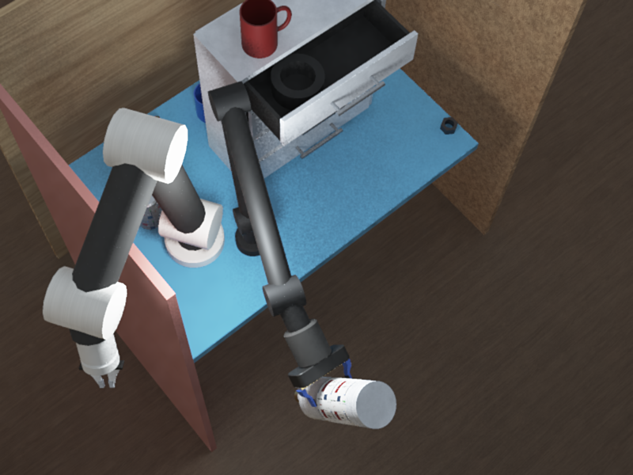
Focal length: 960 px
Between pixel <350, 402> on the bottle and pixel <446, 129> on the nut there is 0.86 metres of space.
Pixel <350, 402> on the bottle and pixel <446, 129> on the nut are 0.86 metres apart.
